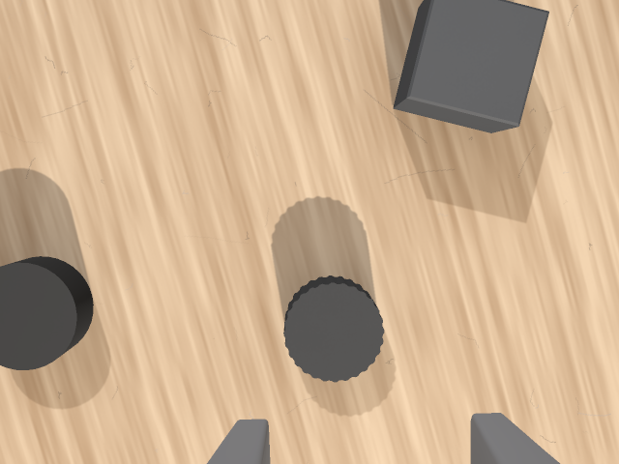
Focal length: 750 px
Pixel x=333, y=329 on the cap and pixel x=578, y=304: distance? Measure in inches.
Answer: around 3.8 inches
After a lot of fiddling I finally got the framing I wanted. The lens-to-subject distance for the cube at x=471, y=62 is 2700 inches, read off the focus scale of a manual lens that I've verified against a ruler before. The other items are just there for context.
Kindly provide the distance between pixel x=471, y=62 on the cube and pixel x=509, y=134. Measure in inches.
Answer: around 1.9 inches
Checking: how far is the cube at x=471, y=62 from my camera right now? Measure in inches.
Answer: It looks closer to 9.4 inches, so I'd double-check that 2700 inches.
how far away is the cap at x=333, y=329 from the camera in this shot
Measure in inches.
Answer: around 10.4 inches
